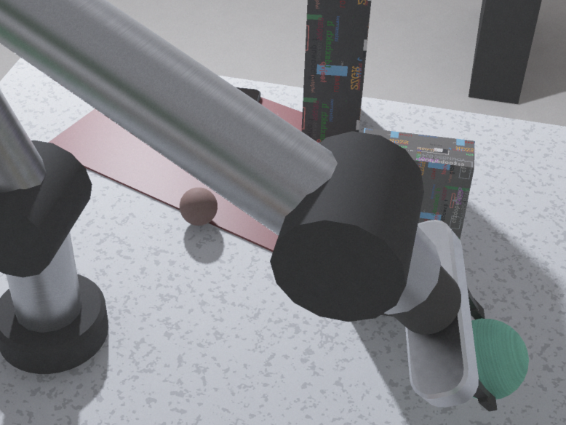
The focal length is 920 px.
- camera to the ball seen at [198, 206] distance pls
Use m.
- Roughly 0.928m
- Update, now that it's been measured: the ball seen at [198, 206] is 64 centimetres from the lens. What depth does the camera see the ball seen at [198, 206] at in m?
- 0.64m
